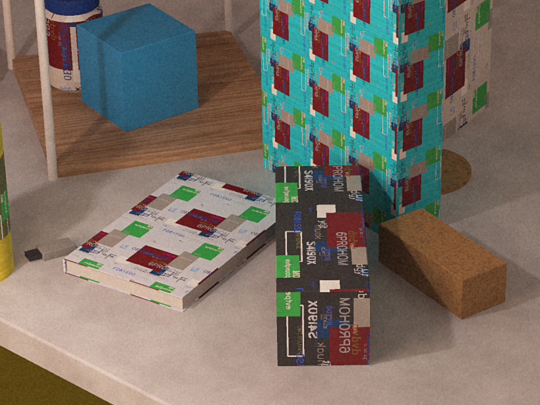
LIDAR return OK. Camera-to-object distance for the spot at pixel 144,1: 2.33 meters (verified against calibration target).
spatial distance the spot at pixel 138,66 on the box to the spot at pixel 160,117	0.07 meters
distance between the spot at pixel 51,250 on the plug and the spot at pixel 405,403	0.38 meters
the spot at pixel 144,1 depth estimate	2.33 meters
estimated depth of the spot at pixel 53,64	2.1 meters
